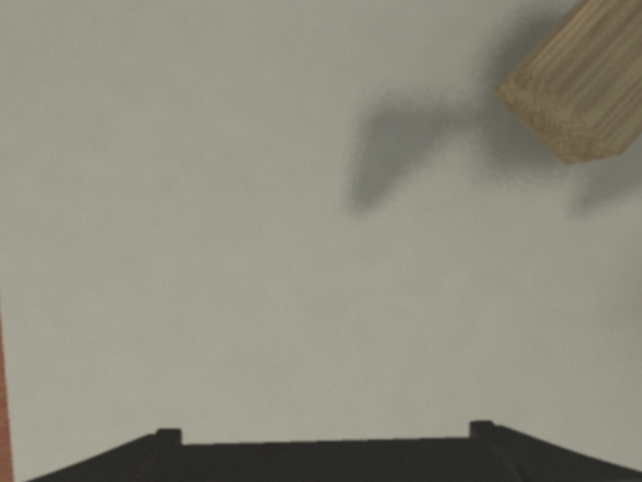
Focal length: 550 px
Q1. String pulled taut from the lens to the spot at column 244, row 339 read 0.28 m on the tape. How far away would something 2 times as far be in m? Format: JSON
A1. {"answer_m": 0.56}

